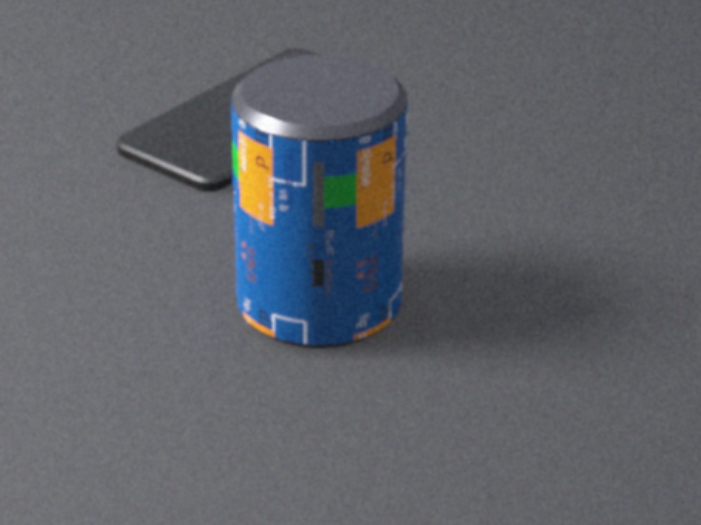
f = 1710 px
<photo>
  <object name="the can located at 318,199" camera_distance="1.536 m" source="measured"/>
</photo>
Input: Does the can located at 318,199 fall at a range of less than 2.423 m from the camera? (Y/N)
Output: Y
